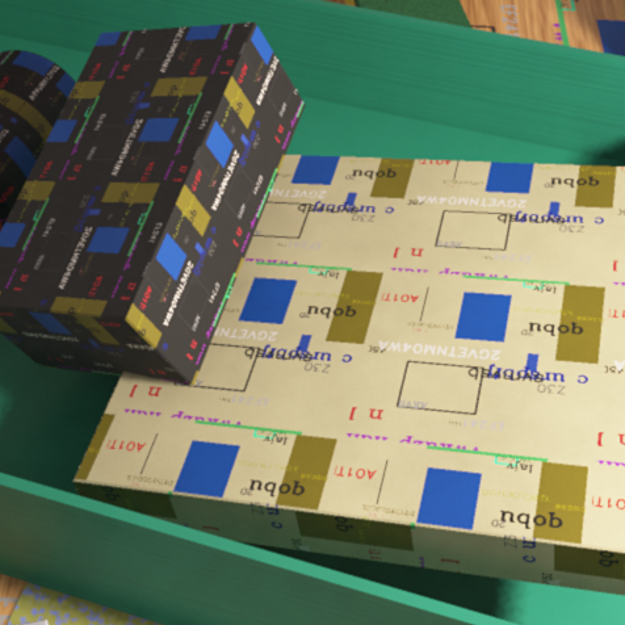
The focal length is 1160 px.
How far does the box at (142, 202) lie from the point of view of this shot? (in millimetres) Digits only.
524

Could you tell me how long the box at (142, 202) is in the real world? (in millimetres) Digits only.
182

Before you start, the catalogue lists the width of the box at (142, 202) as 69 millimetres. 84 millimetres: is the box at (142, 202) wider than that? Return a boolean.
false

